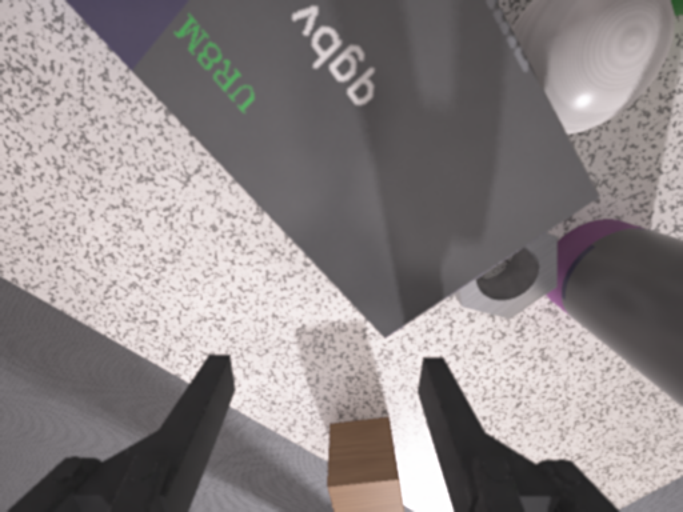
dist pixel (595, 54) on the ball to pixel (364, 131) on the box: 6.4 cm
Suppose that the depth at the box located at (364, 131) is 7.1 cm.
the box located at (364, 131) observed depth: 7.1 cm
